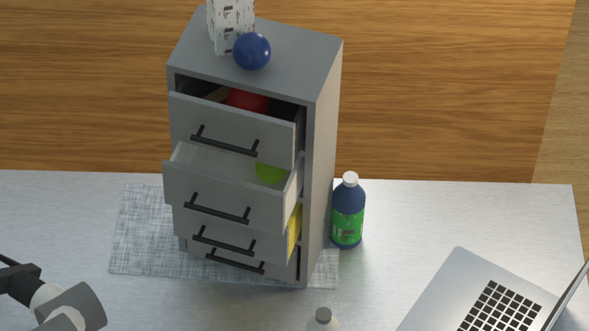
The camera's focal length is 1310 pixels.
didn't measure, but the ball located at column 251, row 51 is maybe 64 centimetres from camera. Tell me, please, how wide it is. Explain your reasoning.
Distance ≈ 219.2 cm
Opposite edges: (234, 60), (269, 42)
Span in the image = sqrt((269 - 234)^2 + (60 - 42)^2) = 39 px
Physical span = distance * span in the image / focal length = 219.2 * 39 / 1310 = 6.5 cm
